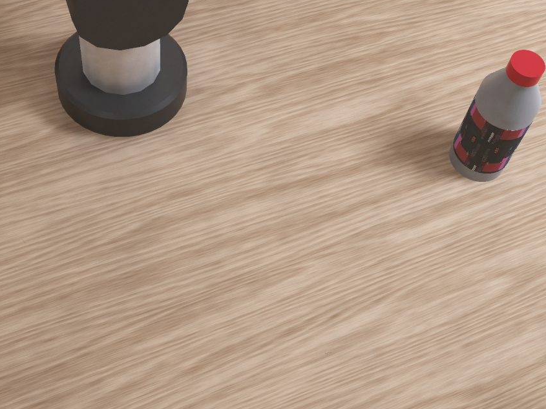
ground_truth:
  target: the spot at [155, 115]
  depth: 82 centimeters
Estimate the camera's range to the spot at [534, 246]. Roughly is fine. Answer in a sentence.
The spot at [534, 246] is at a depth of 82 centimeters.
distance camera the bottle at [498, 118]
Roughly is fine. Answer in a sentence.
The bottle at [498, 118] is at a depth of 77 centimeters.
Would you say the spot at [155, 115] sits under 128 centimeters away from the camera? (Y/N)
Y
